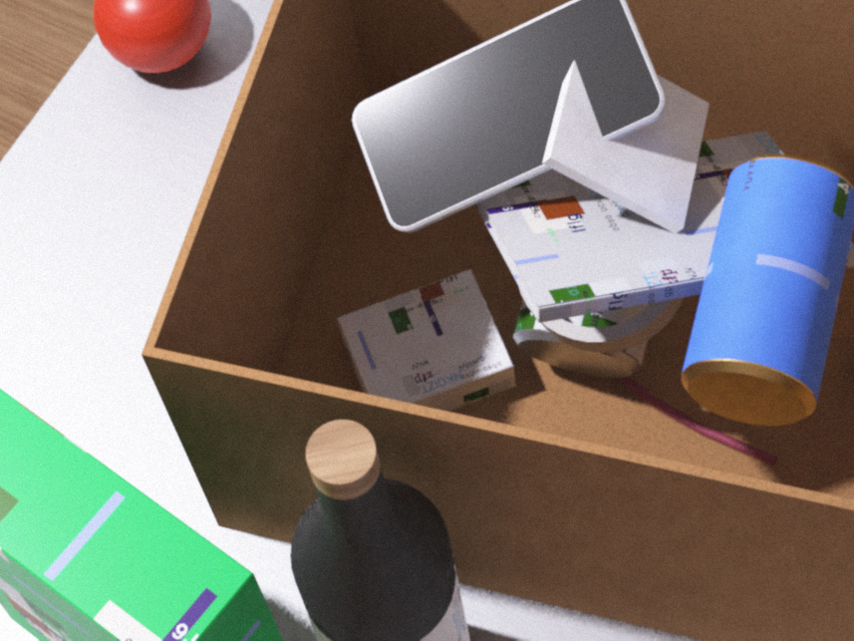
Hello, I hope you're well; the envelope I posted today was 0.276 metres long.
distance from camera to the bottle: 0.95 metres
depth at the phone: 1.11 metres
